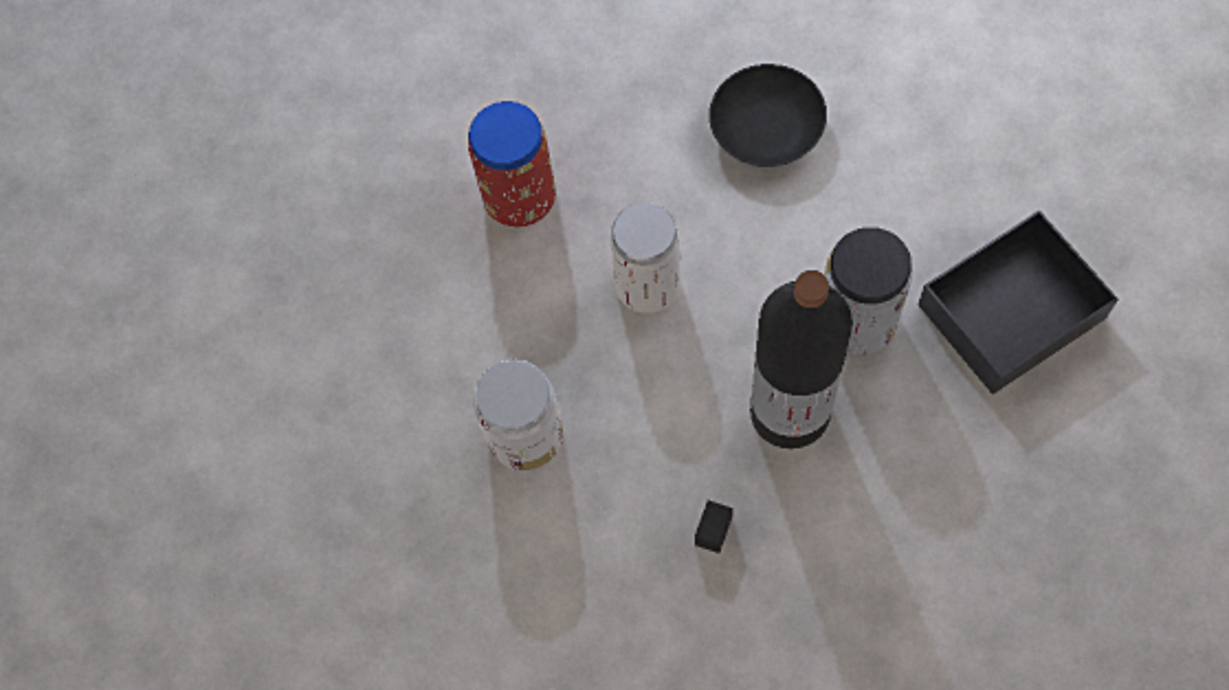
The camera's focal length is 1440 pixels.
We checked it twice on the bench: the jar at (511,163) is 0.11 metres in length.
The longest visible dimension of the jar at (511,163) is 0.11 metres.
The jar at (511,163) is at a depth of 1.17 metres.
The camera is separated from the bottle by 1.02 metres.
